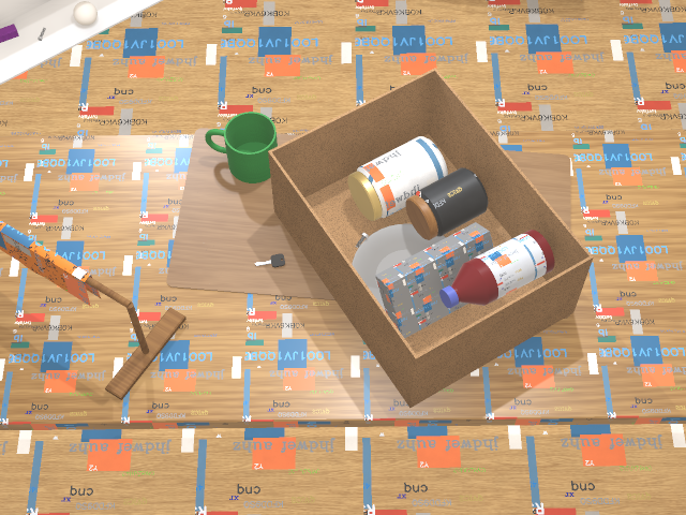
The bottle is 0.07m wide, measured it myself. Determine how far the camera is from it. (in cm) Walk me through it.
Physical span ~ 7.0 cm (from the question)
Edge pixels: (485, 252), (506, 294)
Apparent span = sqrt((506 - 485)**2 + (294 - 252)**2) = 47 px
Focal length ~ 1180 px
Depth = focal length * physical span / apparent span = 1180 * 7.0 / 47 = 175.7 cm
